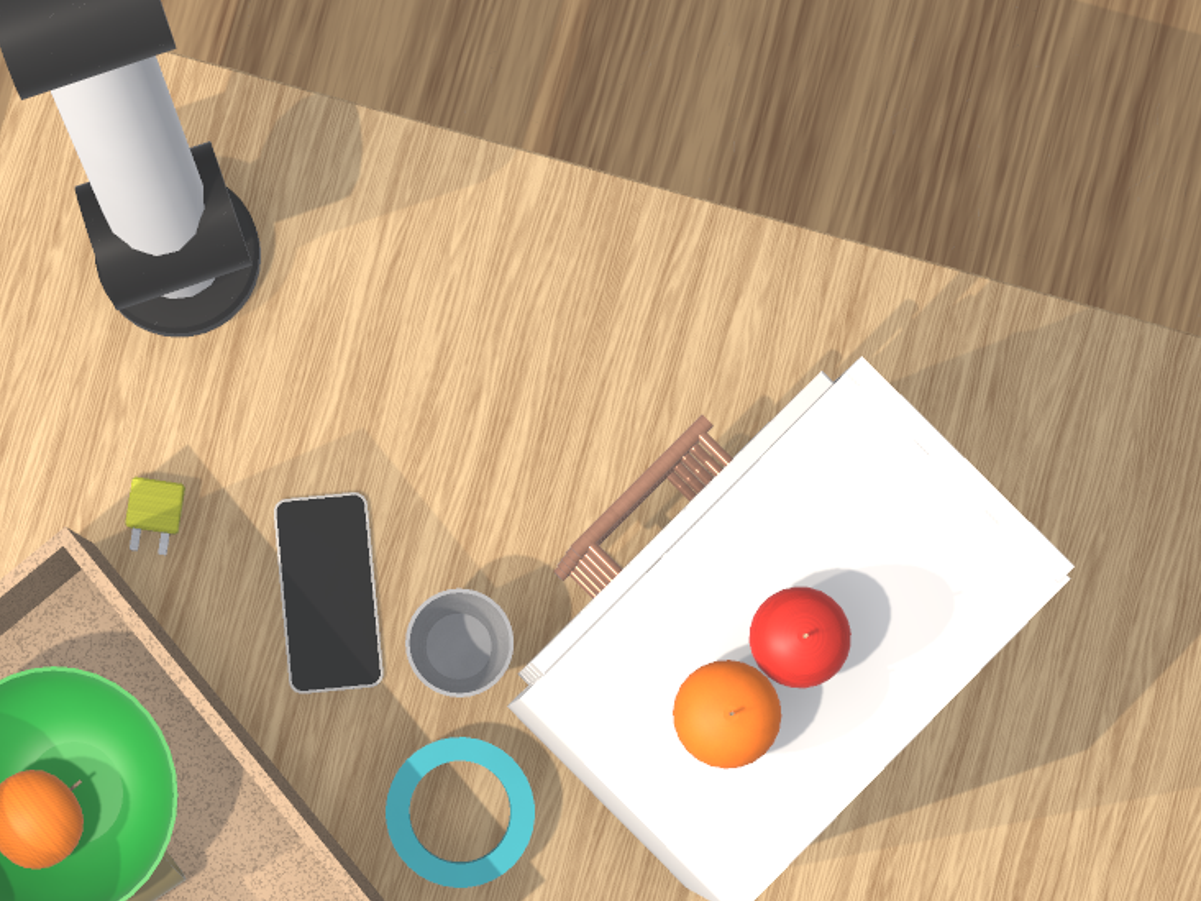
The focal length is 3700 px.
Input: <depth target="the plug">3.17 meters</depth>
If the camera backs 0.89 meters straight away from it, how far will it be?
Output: 4.06 meters
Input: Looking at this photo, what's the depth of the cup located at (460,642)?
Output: approx. 3.17 meters
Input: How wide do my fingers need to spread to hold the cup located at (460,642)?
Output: approx. 0.09 meters
